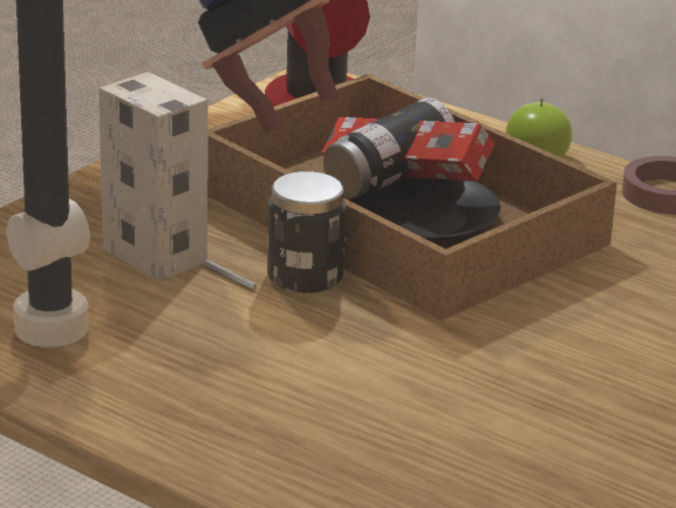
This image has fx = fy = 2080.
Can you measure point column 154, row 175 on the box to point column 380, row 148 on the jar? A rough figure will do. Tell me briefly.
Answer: It comes to 0.3 meters.
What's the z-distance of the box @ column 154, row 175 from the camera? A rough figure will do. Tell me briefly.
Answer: I'd say 2.1 meters.
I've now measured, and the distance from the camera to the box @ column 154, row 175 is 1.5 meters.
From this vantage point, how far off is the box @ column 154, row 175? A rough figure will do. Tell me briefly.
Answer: That's 1.5 meters.
